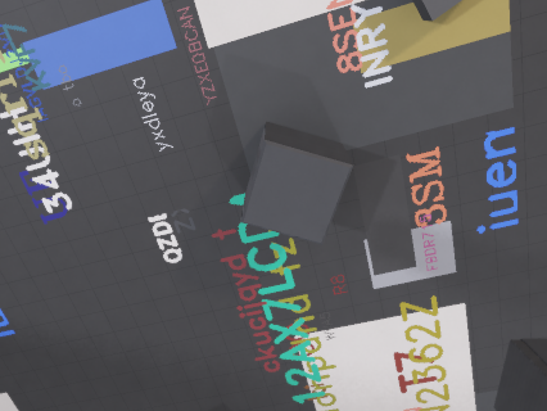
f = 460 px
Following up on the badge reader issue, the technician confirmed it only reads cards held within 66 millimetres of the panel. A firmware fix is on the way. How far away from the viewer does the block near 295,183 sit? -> Roughly 203 millimetres.
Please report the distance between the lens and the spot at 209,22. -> I'd say 217 millimetres.
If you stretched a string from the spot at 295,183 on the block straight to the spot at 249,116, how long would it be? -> Straight line: 50 millimetres.
